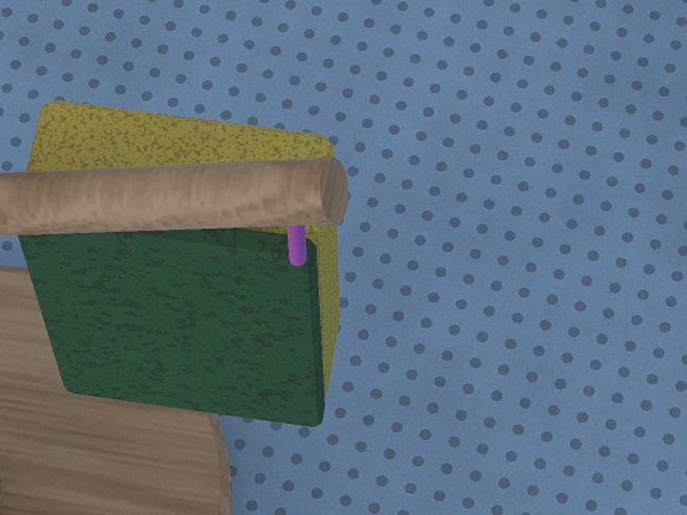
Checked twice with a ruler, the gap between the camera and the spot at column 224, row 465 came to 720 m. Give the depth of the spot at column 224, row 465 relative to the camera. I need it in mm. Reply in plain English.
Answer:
I think there's been a mix-up: it looks like 720 mm, not 720 m.
